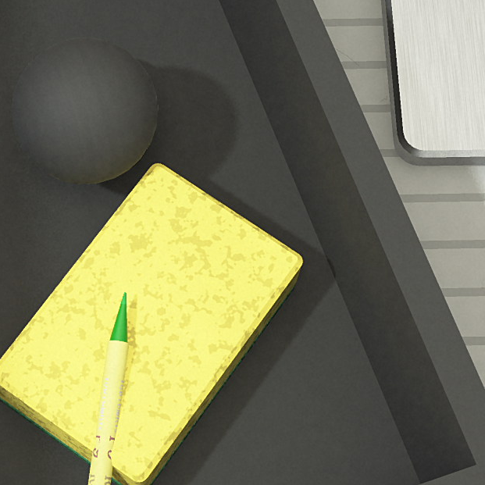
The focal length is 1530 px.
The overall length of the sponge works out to 0.103 metres.
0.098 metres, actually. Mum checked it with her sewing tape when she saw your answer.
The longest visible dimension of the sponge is 0.098 metres.
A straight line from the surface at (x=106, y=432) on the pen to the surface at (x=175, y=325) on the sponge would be 0.043 metres long.
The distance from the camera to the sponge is 0.506 metres.
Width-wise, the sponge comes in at 0.064 metres.
